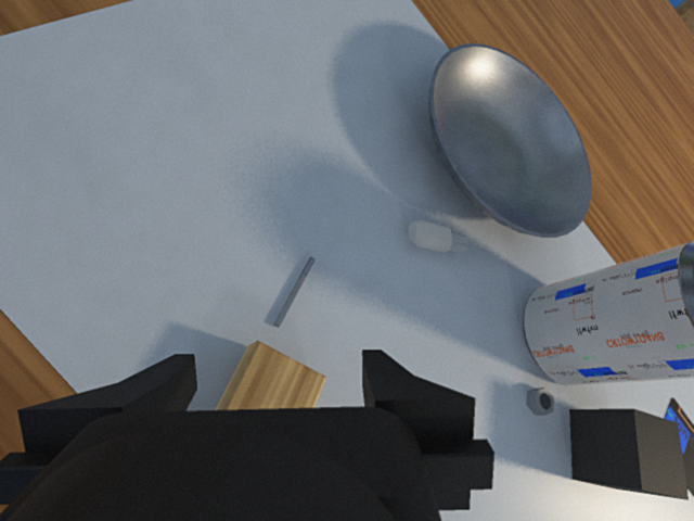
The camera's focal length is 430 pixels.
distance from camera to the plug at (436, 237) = 28 cm.
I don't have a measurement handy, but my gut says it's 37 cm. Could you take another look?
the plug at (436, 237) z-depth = 28 cm.
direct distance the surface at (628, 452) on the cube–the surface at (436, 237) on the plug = 17.6 cm.
